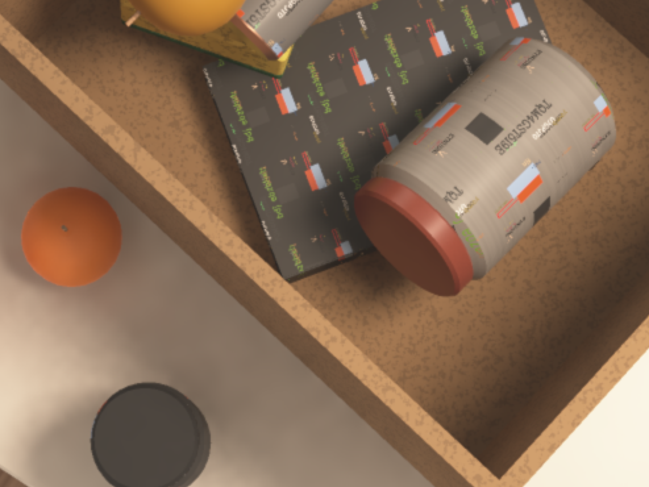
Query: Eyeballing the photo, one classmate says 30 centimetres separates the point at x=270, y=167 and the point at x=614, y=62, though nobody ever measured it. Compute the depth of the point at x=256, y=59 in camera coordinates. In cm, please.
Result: 99.4 centimetres from the camera.
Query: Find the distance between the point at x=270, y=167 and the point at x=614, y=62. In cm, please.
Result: Somewhere around 23.1 centimetres.
